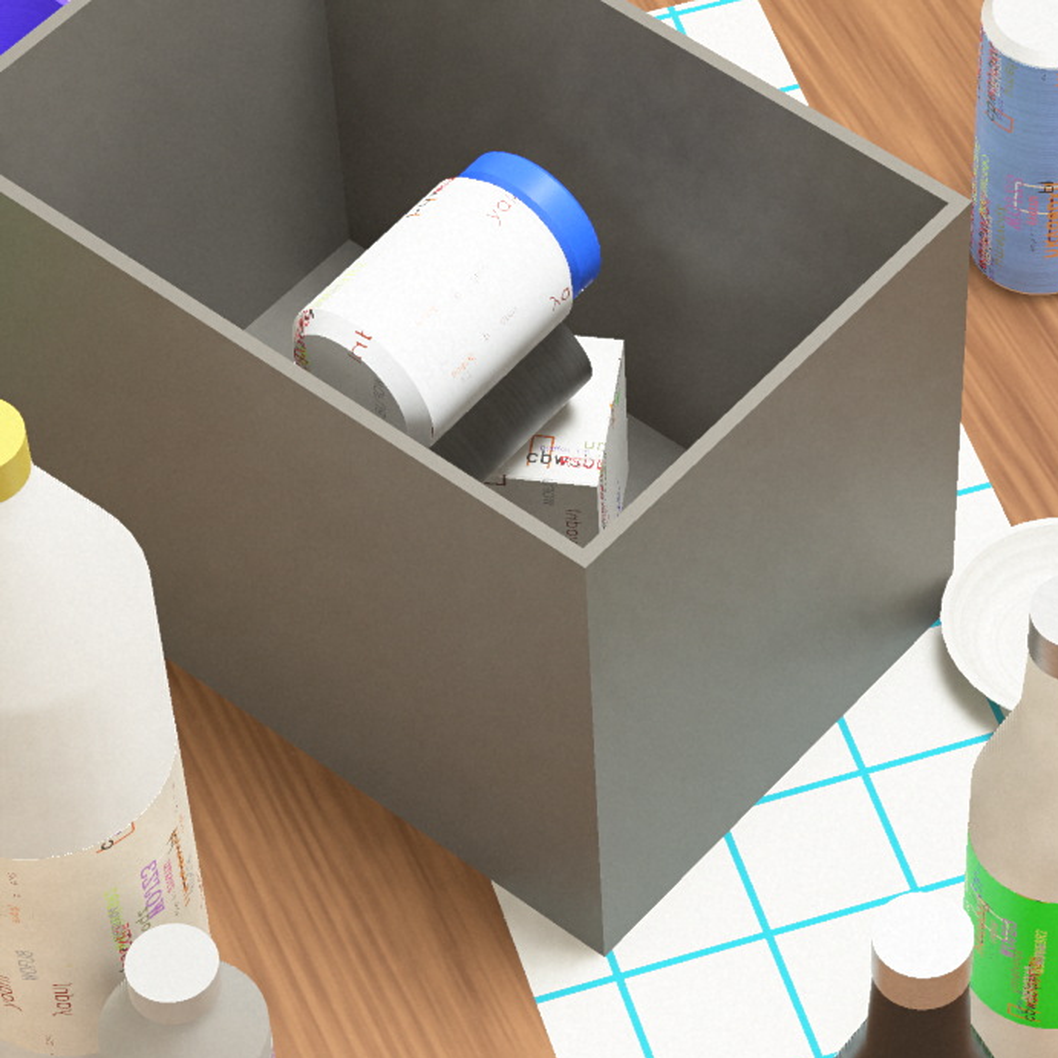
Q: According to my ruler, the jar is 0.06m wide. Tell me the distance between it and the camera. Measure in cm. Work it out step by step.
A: Actual span ≈ 6.0 cm (from the question)
Endpoints: (388, 231), (515, 364)
Span in the image = √((515 - 388)² + (364 - 231)²) = 184 px
Focal length ≈ 4680 px
Distance = focal length × actual span / span in the image = 4680 × 6.0 / 184 = 152.6 cm
